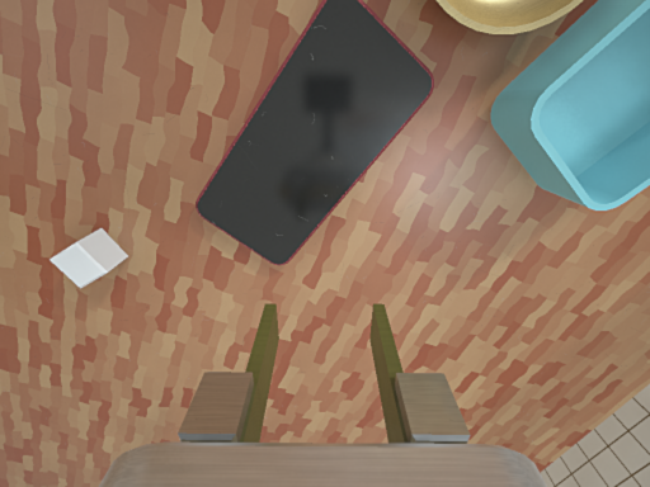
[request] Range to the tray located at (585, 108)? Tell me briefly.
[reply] Estimated at 17.7 cm.
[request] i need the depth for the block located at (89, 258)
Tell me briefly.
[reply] Somewhere near 19.6 cm.
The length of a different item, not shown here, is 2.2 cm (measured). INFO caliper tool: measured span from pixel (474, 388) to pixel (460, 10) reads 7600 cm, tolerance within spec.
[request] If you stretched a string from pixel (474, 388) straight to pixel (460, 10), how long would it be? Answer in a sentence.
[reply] 7600 cm can't be right. It looks like about 29.2 cm.
